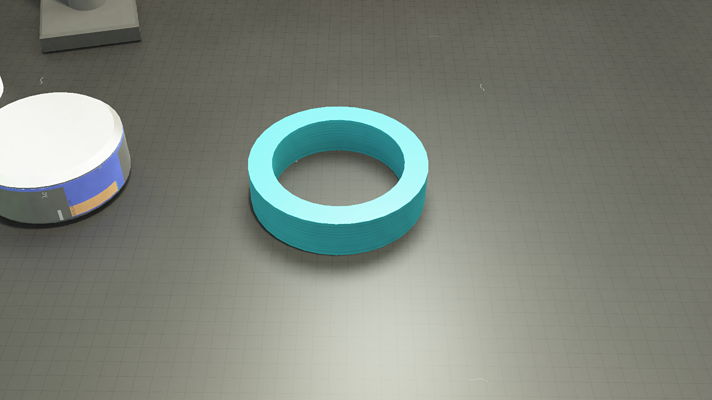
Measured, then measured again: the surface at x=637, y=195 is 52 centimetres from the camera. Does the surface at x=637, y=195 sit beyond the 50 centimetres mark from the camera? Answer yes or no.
yes

